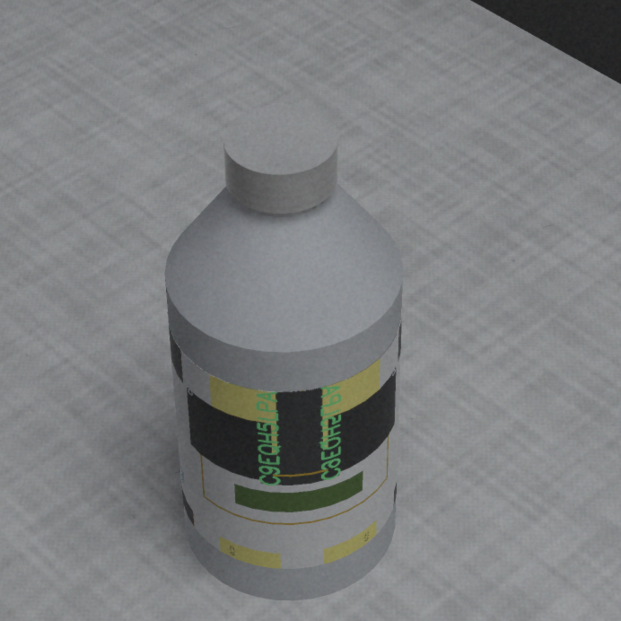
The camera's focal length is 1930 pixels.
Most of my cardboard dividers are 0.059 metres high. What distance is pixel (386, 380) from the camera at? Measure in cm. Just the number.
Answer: 54.1
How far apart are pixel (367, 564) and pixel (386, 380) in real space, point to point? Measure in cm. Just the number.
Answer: 7.3
